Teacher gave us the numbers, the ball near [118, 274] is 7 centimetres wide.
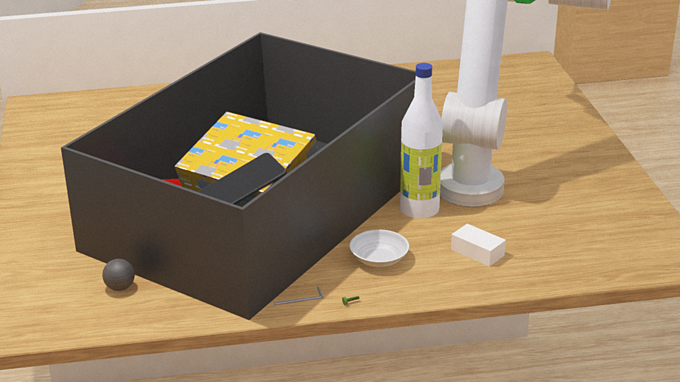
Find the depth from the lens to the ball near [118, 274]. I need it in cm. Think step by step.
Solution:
Real size = 7.0 cm (as stated)
Edges: (107, 286), (130, 263)
Size in the image = √((130 − 107)² + (286 − 263)²) = 33 px
Focal length ≈ 1200 px
Depth = focal length × real size ÷ size in the image = 1200 × 7.0 ÷ 33 = 254.5 cm
